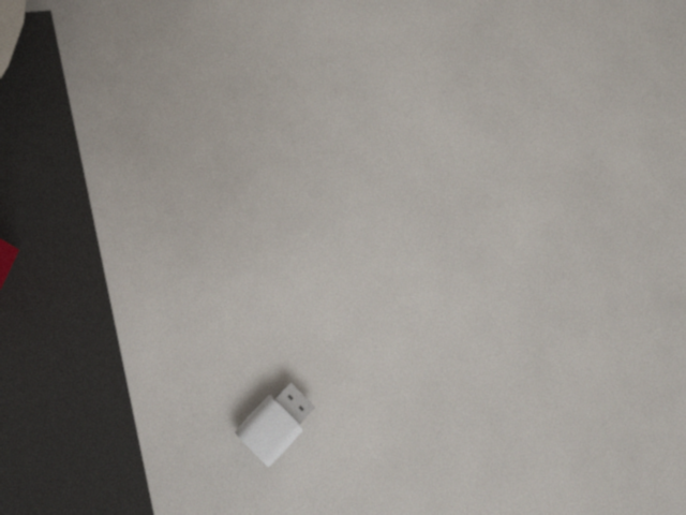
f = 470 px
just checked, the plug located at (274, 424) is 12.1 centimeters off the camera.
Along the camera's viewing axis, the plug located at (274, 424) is 12.1 centimeters out.
